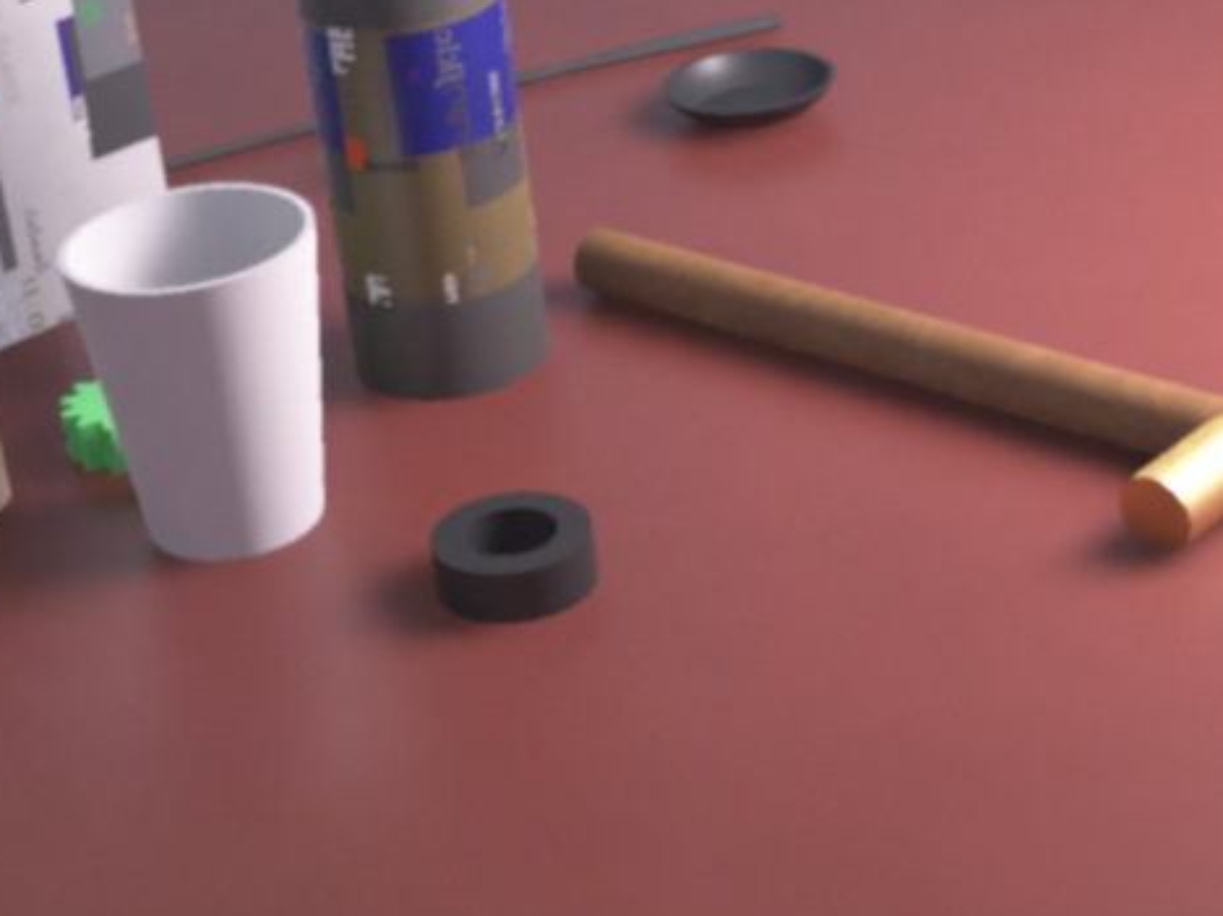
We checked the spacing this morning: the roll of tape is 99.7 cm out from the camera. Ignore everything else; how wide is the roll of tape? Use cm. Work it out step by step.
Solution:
Depth: about 99.7 cm (as stated)
Opposite edges: (433, 570), (593, 545)
Apparent span = sqrt((593 - 433)^2 + (570 - 545)^2) = 162 px
Focal length: about 3050 px
Actual span = depth * apparent span / focal length = 99.7 * 162 / 3050 = 5.3 cm
